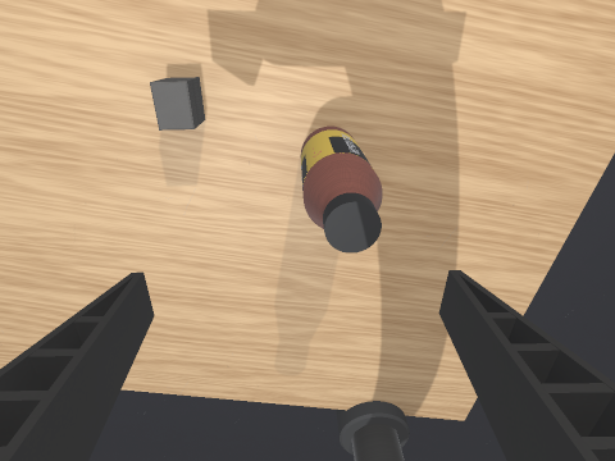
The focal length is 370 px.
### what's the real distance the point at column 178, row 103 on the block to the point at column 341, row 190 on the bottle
Around 13.9 centimeters

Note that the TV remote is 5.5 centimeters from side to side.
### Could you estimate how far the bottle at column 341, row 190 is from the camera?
Around 20.1 centimeters

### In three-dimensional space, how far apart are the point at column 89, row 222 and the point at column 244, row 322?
Around 18.1 centimeters

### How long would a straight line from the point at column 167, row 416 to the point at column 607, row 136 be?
Around 171 centimeters

